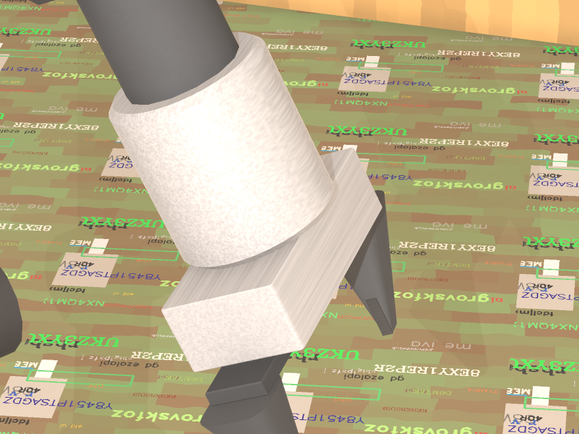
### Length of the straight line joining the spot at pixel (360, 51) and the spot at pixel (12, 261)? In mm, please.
The distance is about 776 mm.

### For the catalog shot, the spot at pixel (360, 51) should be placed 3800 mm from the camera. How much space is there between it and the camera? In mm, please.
Around 3488 mm.

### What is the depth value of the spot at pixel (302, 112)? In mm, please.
I'd estimate 3308 mm.

